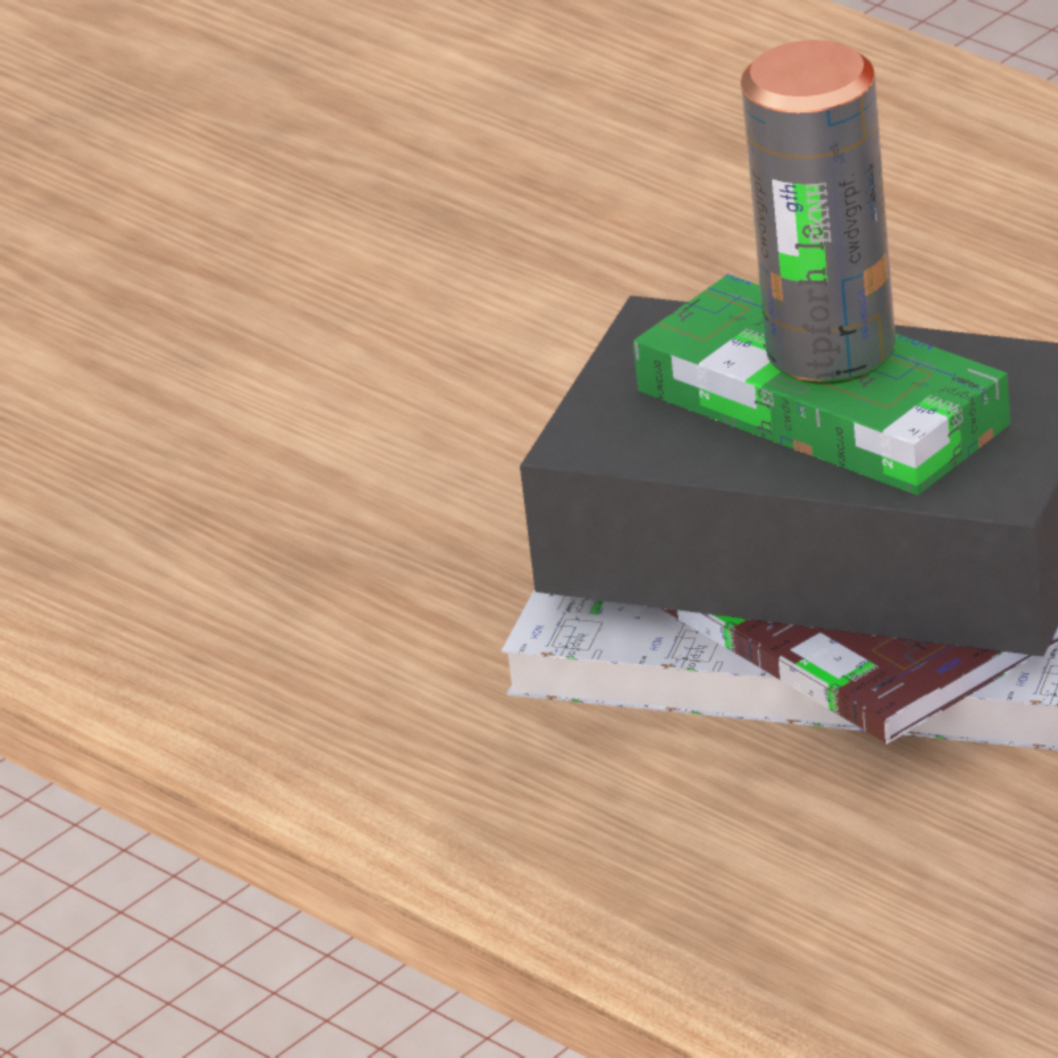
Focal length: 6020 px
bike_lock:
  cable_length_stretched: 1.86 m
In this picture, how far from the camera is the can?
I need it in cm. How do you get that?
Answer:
Physical size ~ 14.0 cm
Endpoints: (804, 40), (833, 383)
Size in pixels = sqrt((833 - 804)**2 + (383 - 40)**2) = 344 px
Distance from the camera = focal length * physical size / size in pixels = 6020 * 14.0 / 344 = 245.0 cm
